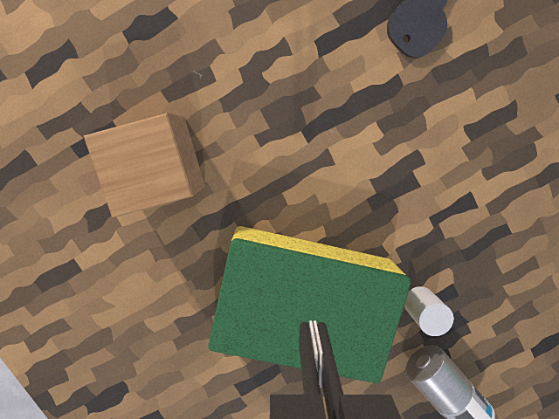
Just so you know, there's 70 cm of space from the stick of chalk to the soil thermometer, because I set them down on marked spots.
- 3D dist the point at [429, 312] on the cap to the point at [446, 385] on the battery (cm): 4
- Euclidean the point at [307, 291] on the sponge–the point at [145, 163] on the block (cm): 10
